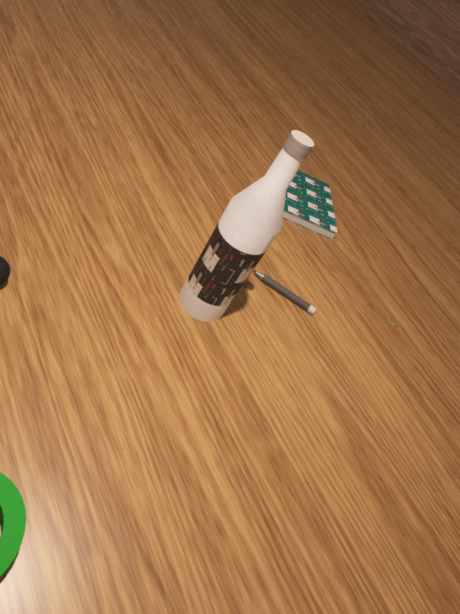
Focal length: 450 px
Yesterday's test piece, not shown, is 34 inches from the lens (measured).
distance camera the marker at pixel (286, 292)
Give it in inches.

Looks like 31.6 inches.

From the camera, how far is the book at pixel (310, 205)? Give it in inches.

Maybe 40.6 inches.

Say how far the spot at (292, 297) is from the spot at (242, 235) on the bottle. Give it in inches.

Close to 10.4 inches.

